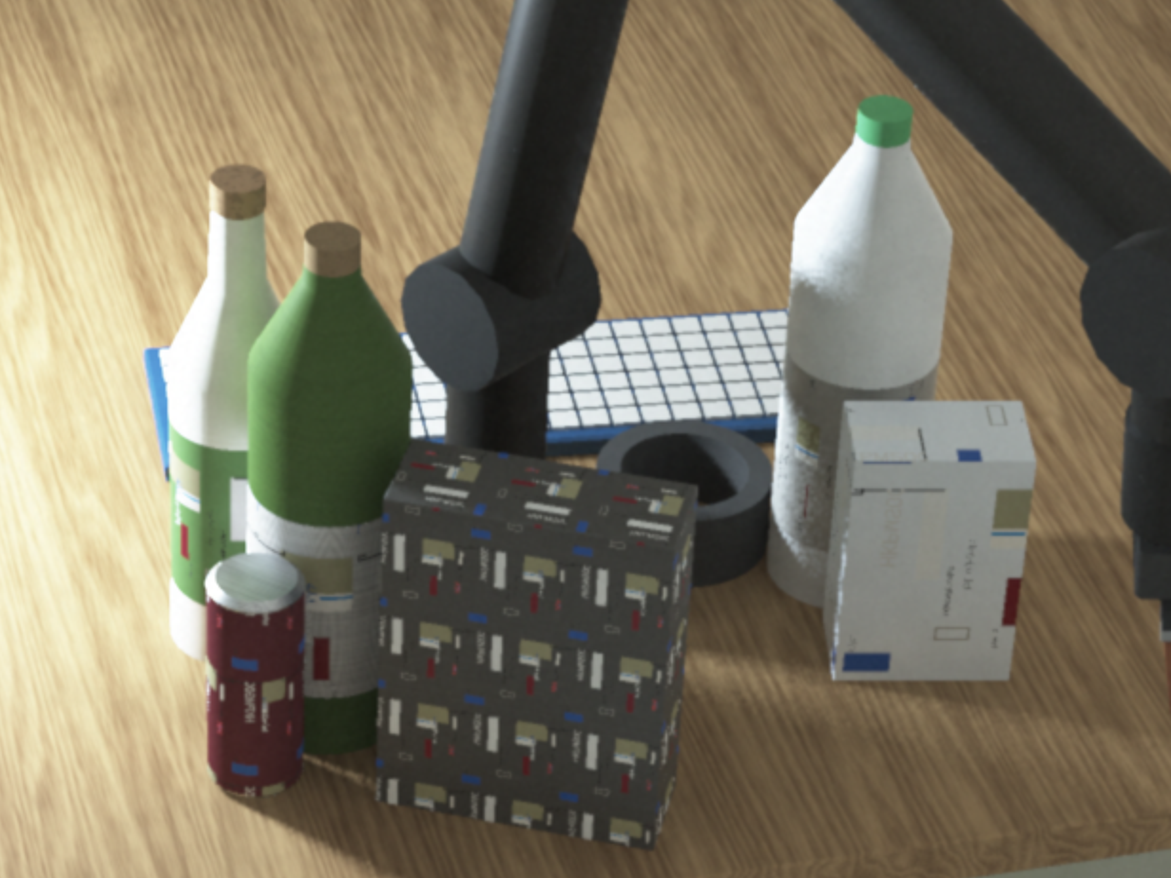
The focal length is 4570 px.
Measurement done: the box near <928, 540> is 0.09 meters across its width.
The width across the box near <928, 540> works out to 0.09 meters.
